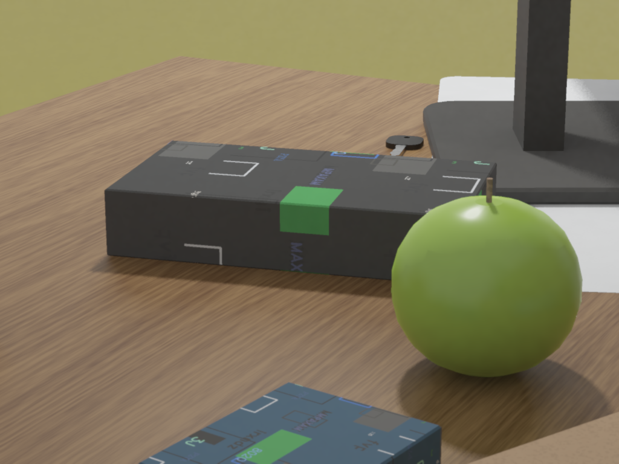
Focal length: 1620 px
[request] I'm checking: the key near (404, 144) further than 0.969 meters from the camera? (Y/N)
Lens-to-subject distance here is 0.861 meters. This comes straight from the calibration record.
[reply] N
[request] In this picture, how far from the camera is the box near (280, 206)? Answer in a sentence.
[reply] Seen from the camera, the box near (280, 206) lies at a depth of 0.666 meters.
